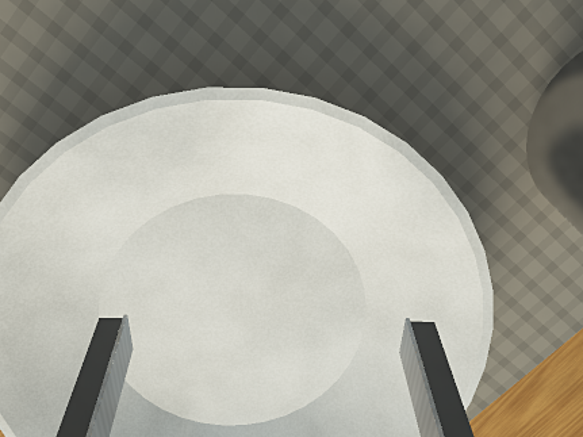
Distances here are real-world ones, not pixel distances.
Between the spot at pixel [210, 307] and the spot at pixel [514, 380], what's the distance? 0.116 m.
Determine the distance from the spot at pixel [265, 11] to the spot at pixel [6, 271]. 0.102 m.
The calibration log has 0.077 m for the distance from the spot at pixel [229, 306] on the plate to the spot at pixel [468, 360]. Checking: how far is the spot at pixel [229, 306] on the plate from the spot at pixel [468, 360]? 0.077 m.
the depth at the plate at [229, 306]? 0.187 m.
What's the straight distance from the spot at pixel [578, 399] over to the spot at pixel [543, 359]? 0.029 m.
